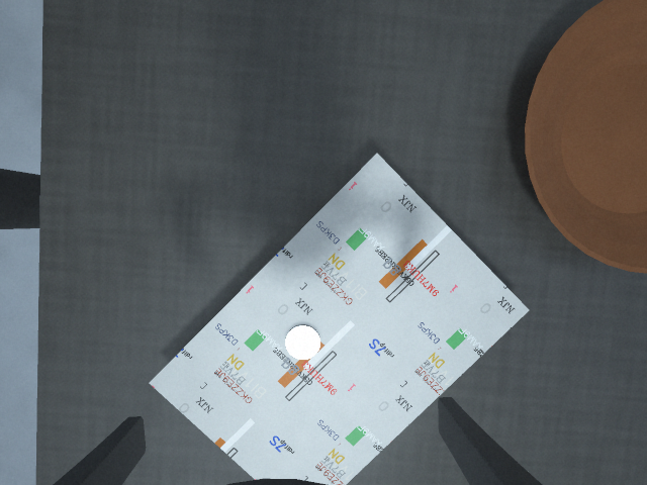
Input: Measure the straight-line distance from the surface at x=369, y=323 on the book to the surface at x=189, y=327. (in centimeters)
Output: Looks like 11.7 cm.
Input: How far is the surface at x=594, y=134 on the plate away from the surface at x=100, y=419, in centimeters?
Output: Around 36.7 cm, point to point.
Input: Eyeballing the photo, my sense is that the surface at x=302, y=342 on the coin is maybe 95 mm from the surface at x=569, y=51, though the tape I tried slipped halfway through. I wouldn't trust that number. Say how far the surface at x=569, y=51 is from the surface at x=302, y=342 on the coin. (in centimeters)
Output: Around 22.5 cm, point to point.
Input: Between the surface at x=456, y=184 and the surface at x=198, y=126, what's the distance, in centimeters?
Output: That's roughly 16.7 cm.
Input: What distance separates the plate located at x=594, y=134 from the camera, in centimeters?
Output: About 19.4 cm from the camera.
